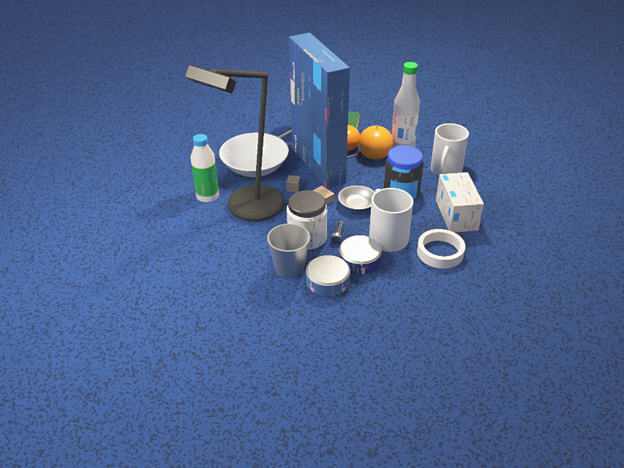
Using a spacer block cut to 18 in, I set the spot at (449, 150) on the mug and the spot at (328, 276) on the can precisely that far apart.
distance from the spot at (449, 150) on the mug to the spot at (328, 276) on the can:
18 in.
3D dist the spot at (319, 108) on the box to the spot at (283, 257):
14.2 in.
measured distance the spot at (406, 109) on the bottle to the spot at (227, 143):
16.7 in.
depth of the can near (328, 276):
48.7 in.
